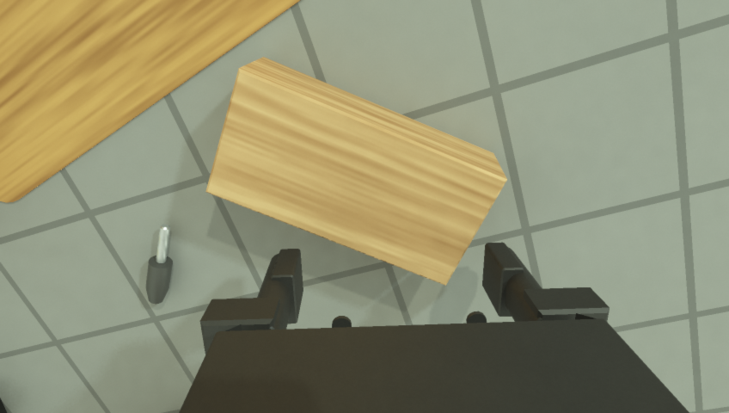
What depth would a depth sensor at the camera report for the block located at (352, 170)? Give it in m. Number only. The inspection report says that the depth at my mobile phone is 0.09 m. 0.148
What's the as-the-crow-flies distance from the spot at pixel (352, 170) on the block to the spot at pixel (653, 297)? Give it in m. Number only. 0.137
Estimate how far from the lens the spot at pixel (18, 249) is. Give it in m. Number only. 0.207
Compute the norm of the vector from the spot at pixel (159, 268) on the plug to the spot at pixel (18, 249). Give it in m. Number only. 0.07
